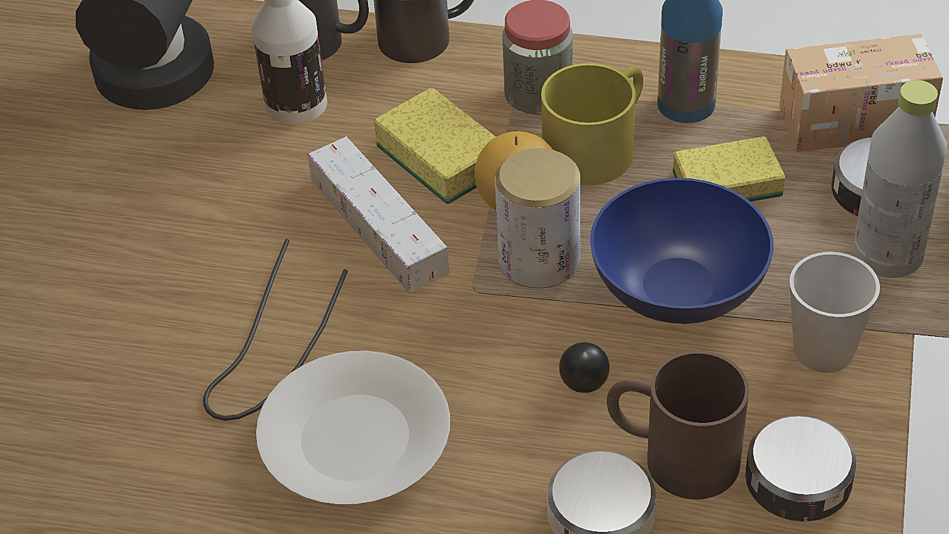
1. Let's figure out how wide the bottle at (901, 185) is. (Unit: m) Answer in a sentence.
The span of the bottle at (901, 185) from edge to edge is 0.06 metres.
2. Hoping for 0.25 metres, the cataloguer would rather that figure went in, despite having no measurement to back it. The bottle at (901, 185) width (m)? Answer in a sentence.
Width-wise, the bottle at (901, 185) comes in at 0.06 metres.
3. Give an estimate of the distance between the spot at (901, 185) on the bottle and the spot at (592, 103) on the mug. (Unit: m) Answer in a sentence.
The direct distance between the spot at (901, 185) on the bottle and the spot at (592, 103) on the mug works out to 0.34 metres.
